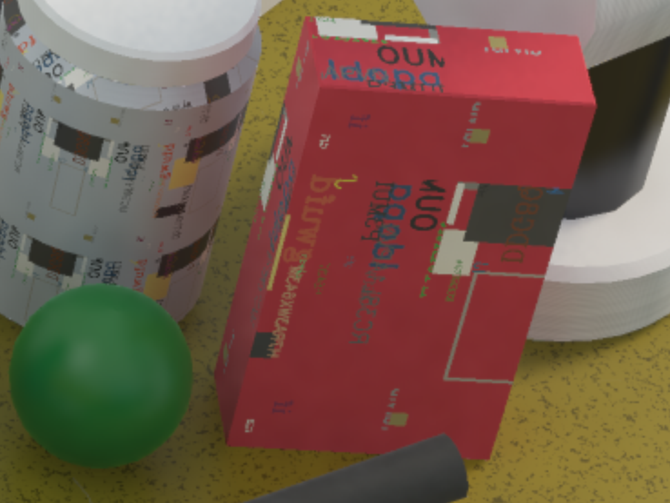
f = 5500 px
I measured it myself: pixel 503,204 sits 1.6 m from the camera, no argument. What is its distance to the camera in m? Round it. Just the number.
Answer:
1.6
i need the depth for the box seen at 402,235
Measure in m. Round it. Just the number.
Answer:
1.6
